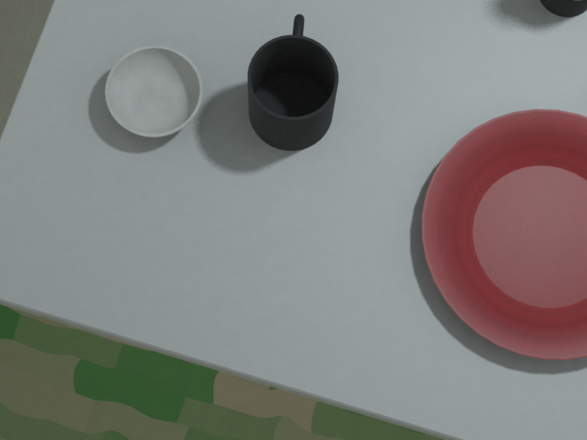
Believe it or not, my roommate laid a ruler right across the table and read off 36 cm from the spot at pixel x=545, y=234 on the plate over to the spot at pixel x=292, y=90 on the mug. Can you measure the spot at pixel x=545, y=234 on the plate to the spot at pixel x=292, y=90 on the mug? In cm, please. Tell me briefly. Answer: According to the information above, 36 cm.
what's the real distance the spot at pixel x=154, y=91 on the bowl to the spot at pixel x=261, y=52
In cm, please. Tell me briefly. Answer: Straight line: 17 cm.
